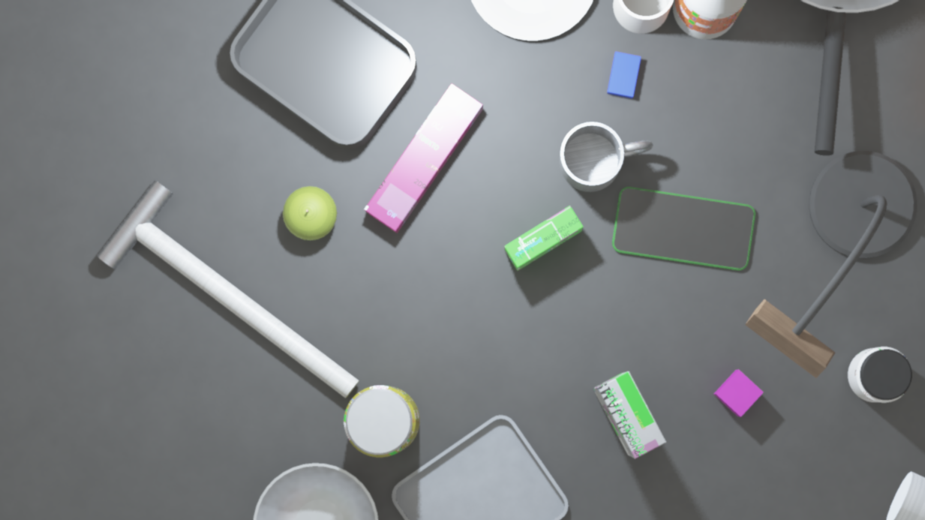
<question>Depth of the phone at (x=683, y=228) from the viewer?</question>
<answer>2.76 m</answer>
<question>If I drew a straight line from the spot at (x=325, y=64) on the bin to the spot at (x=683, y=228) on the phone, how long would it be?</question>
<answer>0.46 m</answer>
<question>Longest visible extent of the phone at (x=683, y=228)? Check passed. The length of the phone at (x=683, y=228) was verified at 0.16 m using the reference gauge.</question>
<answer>0.16 m</answer>
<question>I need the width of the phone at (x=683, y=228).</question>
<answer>0.08 m</answer>
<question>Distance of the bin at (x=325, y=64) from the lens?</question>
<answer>2.81 m</answer>
